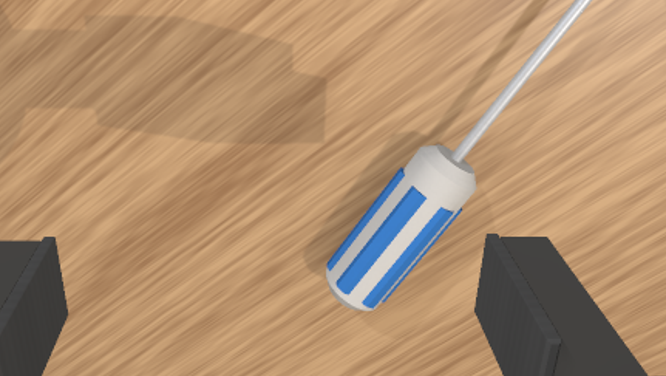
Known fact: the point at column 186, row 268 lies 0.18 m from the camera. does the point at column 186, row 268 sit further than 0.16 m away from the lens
yes

